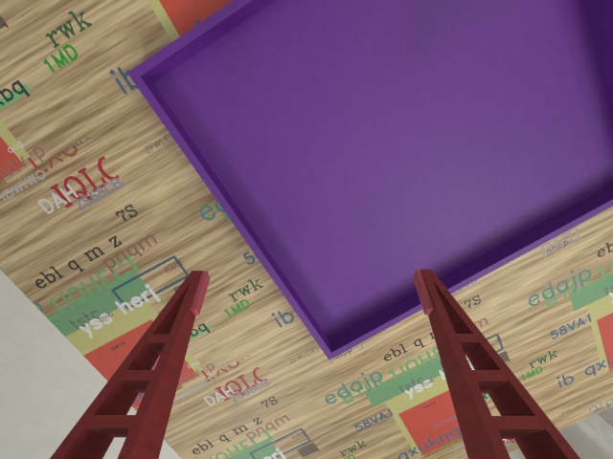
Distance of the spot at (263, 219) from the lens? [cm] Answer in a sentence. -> The distance from the camera to the spot at (263, 219) is 17.9 centimetres.
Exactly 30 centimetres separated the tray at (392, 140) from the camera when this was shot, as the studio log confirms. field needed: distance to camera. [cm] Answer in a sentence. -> The depth of the tray at (392, 140) is 30 centimetres.
